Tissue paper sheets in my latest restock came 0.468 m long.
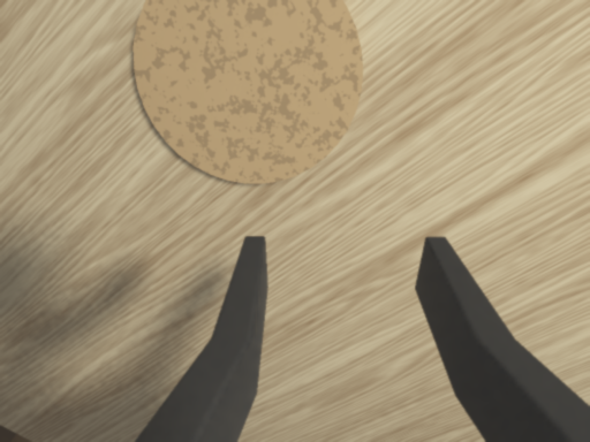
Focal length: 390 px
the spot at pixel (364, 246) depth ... 0.204 m
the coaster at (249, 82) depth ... 0.16 m
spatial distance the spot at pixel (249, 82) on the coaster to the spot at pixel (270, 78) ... 0.009 m
